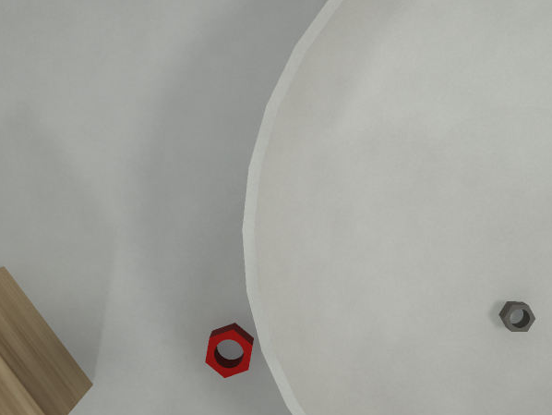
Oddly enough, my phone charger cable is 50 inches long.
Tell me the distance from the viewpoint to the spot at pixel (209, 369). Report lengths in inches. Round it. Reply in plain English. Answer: The depth is 8 inches.
